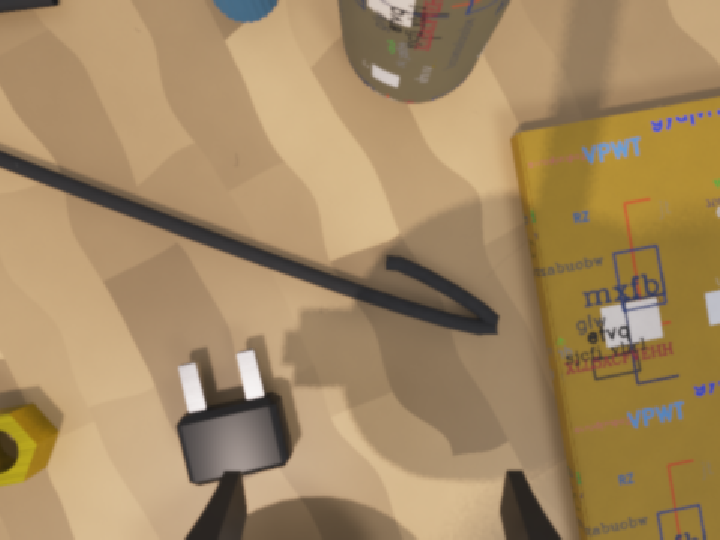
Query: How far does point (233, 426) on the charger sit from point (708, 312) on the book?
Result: Around 18.3 centimeters
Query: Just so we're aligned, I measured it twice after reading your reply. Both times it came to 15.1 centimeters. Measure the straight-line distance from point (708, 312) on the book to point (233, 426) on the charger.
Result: 15.1 centimeters
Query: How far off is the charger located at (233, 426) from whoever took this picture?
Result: Around 15.4 centimeters
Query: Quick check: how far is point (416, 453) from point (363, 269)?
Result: Around 6.3 centimeters
